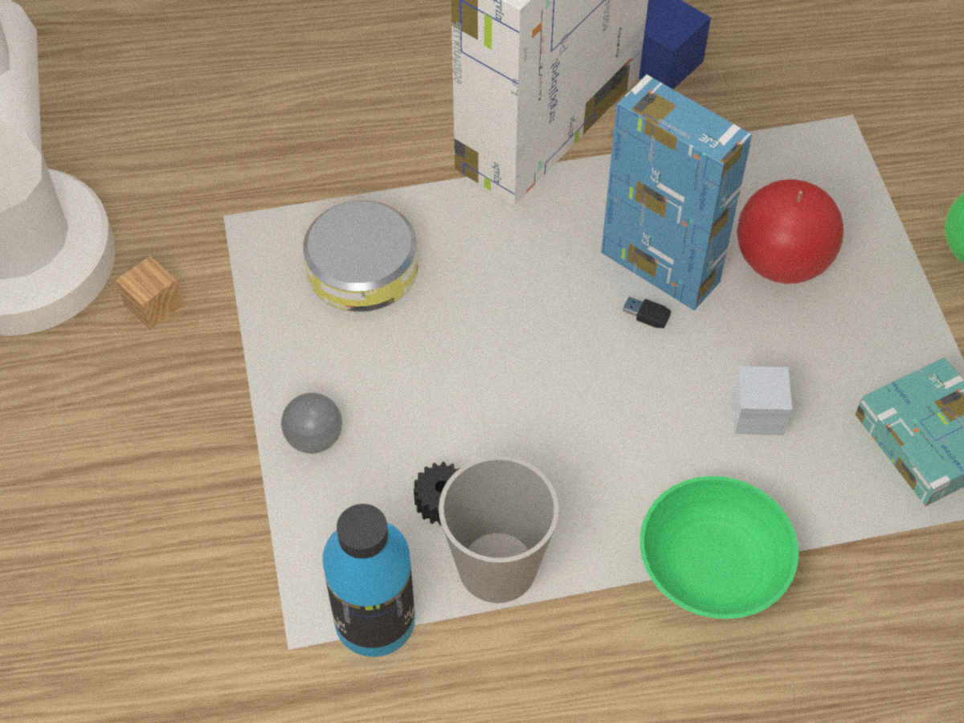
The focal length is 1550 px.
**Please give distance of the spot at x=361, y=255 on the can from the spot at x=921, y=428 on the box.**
It's about 420 mm.

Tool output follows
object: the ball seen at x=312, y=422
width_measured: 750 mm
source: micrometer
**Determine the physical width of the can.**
84 mm or so.

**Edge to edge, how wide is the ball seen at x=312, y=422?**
About 41 mm, going by the photo. Is 750 mm a typo?

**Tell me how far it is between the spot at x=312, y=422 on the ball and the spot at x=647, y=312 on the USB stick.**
Around 267 mm, point to point.

